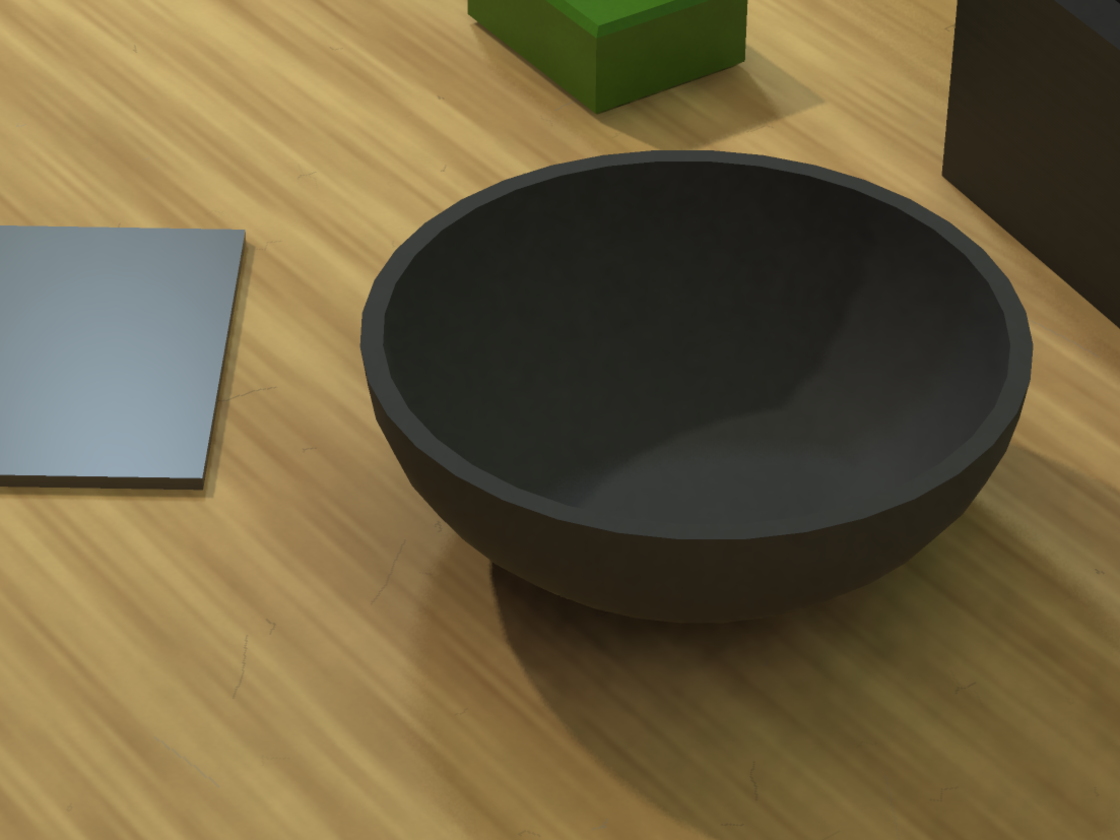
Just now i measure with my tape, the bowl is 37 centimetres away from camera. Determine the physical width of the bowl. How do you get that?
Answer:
Depth ~ 37.0 cm (your figure)
Edges: (368, 386), (1028, 386)
Apparent size = 1028 - 368 = 660 px
Focal length ~ 3310 px
True size = depth * apparent size / focal length = 37.0 * 660 / 3310 = 7.4 cm
